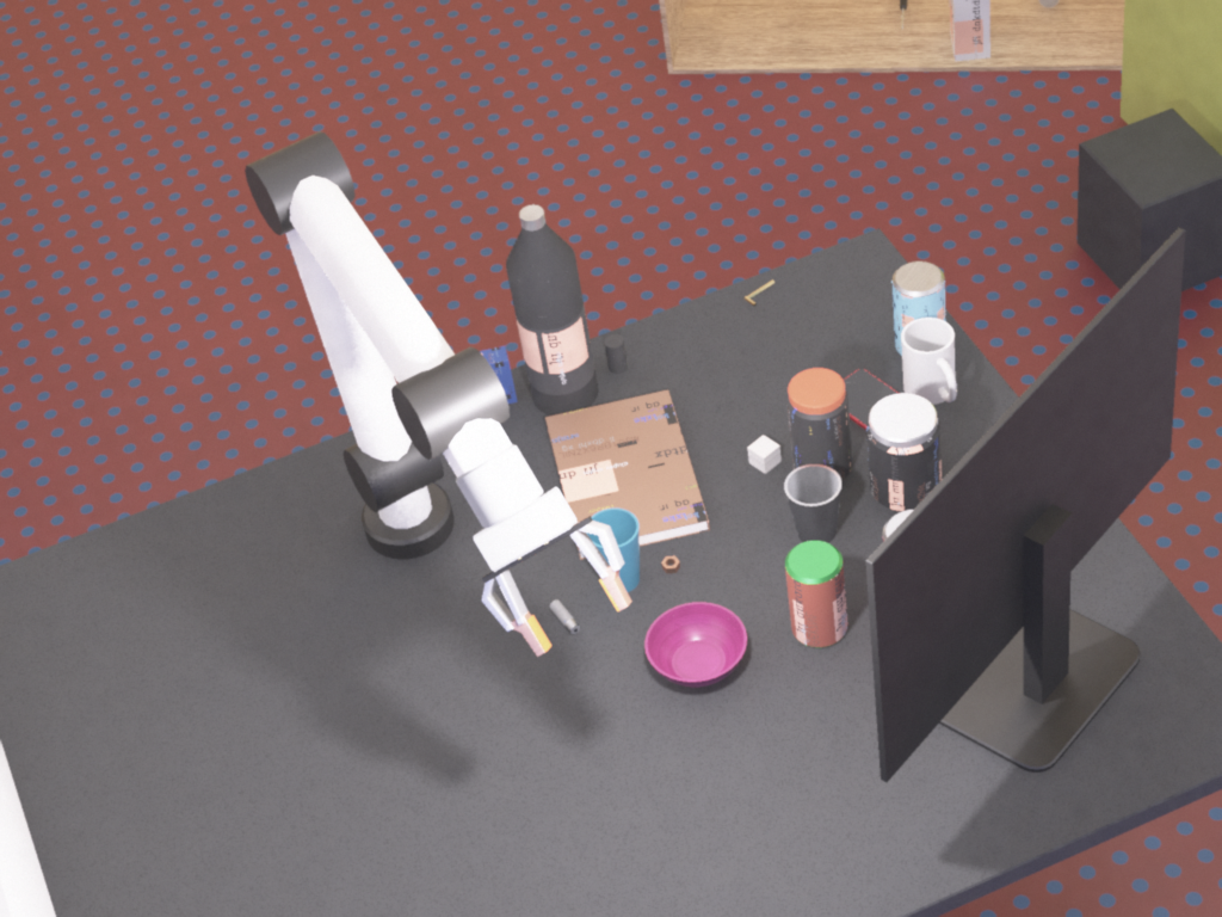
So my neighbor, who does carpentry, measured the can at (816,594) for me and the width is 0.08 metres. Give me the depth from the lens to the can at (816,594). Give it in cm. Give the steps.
True size ~ 8.0 cm (as stated)
Edges: (788, 596), (844, 591)
Size in the image = sqrt((844 - 788)**2 + (596 - 591)**2) = 56 px
Focal length ~ 2420 px
Distance from the camera = focal length * true size / size in the image = 2420 * 8.0 / 56 = 345.7 cm
